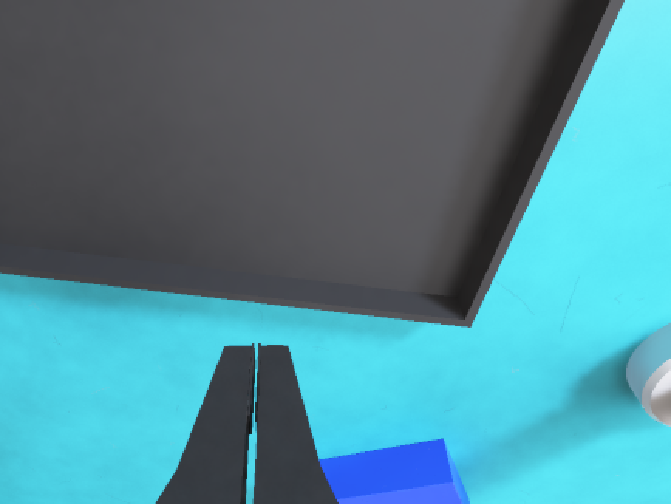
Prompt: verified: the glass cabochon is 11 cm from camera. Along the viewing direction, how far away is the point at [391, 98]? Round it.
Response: It's about 20 cm away.

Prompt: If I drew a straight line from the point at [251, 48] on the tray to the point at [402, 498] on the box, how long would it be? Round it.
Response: The distance is about 31 cm.

